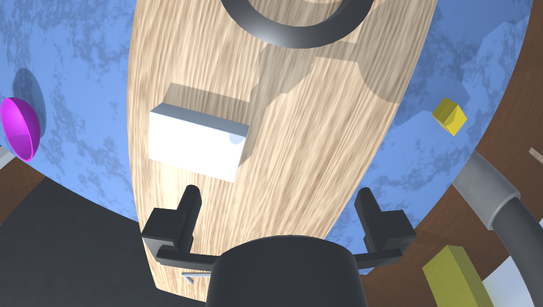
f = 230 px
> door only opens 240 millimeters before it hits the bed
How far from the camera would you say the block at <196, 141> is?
172 millimeters.
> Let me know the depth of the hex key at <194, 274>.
316 millimeters.
